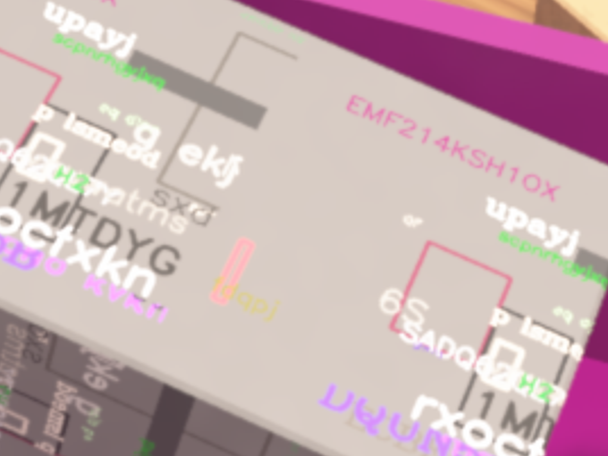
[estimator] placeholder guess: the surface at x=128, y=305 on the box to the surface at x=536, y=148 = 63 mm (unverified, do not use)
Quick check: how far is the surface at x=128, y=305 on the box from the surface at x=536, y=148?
68 mm
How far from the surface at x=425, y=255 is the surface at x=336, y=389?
27 mm
